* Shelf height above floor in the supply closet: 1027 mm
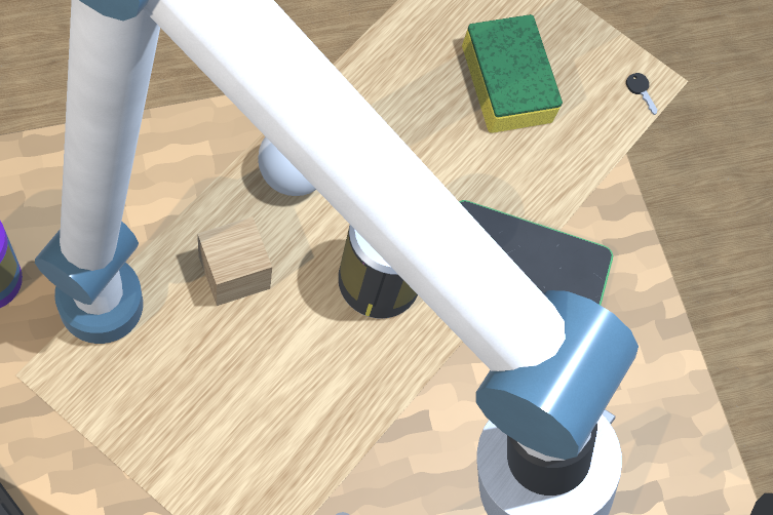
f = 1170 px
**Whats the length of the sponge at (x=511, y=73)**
108 mm

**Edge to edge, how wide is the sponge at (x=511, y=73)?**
72 mm

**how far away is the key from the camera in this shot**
1140 mm

